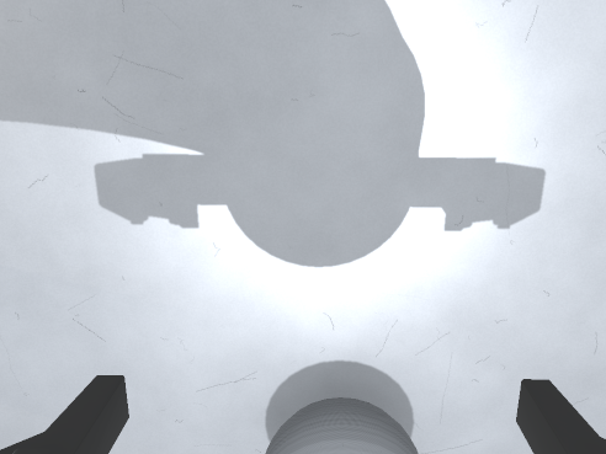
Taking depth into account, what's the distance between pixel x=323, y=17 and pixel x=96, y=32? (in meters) 0.08 m.
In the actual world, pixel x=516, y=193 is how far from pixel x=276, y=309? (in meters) 0.11 m.
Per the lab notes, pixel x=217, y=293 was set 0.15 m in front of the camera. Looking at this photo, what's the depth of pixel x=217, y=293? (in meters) 0.15 m.
